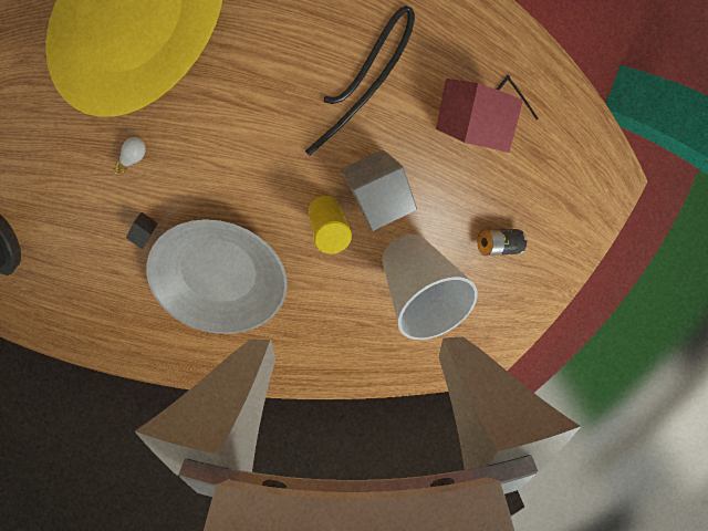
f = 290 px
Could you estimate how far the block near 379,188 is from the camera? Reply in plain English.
The camera is 21.5 centimetres from the block near 379,188.
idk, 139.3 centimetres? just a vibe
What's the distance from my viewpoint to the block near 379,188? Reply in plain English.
The camera is 21.5 centimetres from the block near 379,188.
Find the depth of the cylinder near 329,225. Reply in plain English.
22.2 centimetres, roughly.
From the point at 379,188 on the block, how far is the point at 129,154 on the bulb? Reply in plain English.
roughly 20.9 centimetres
